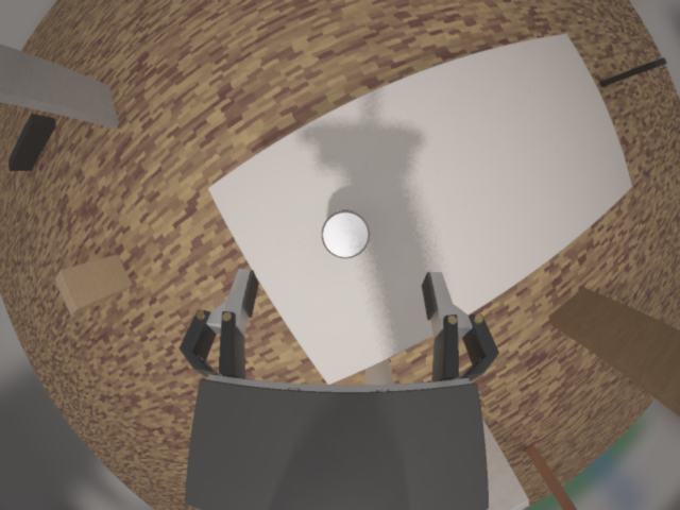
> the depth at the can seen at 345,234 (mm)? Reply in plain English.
Measured from the camera, the can seen at 345,234 is 402 mm away.
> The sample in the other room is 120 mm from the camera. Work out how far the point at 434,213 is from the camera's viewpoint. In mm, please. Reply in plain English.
The point at 434,213 has a depth from the camera of 501 mm.
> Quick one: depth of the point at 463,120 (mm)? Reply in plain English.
Along the camera's viewing axis, the point at 463,120 is 465 mm out.
